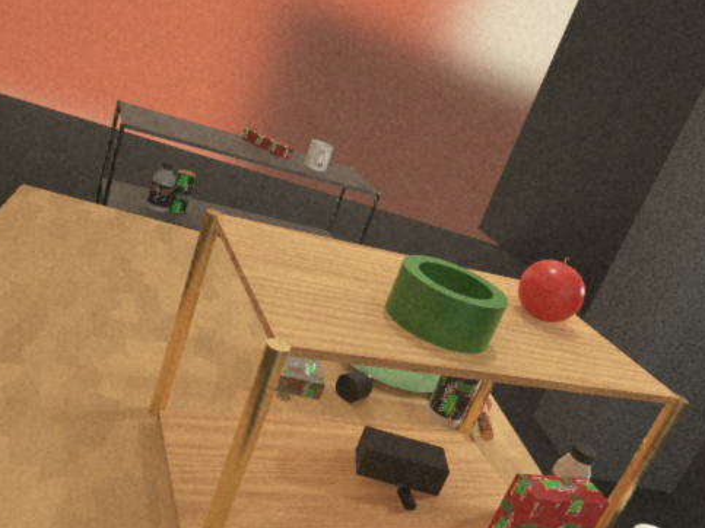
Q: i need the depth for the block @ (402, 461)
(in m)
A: about 0.808 m
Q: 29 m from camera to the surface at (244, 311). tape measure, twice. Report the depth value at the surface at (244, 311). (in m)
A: It looks closer to 1.148 m, so I'd double-check that 29 m.
